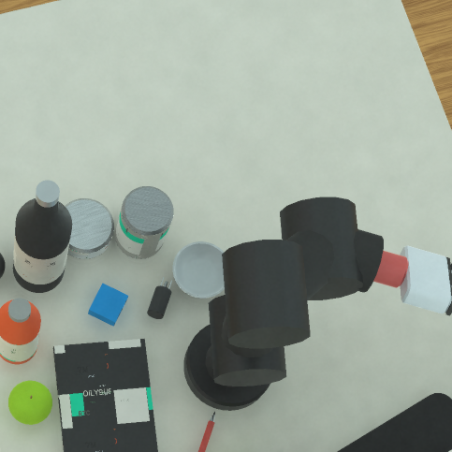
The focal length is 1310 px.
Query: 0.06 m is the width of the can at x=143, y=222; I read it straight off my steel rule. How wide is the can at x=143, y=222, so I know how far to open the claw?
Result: 0.06 m.
